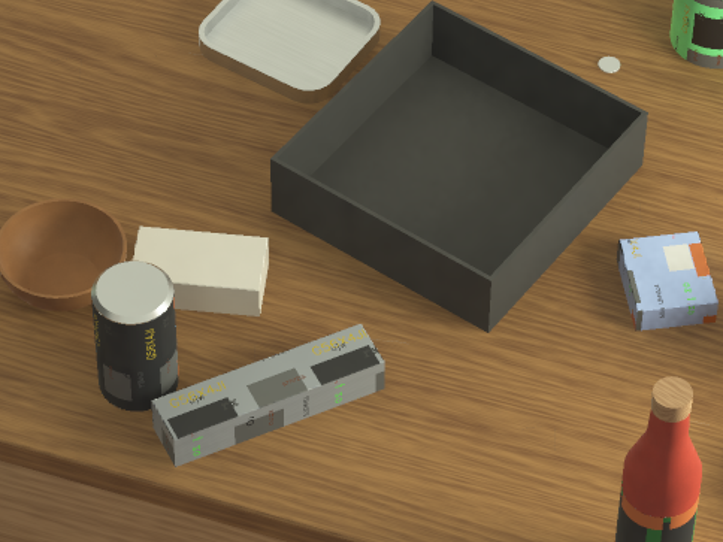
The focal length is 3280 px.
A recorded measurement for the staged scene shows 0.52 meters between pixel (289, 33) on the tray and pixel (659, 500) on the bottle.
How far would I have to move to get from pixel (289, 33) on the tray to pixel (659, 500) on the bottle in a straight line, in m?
0.52 meters
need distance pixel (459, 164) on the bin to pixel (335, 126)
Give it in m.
0.09 meters
